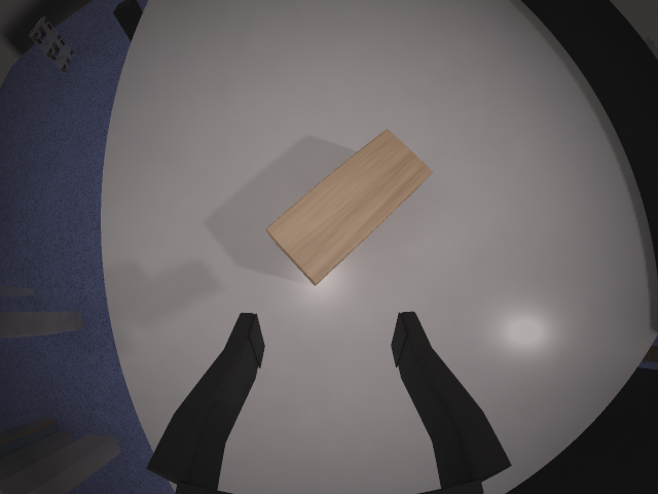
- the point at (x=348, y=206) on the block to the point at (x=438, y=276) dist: 4.4in.
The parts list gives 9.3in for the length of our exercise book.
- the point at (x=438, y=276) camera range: 8.9in.
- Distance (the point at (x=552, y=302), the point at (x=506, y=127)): 8.7in.
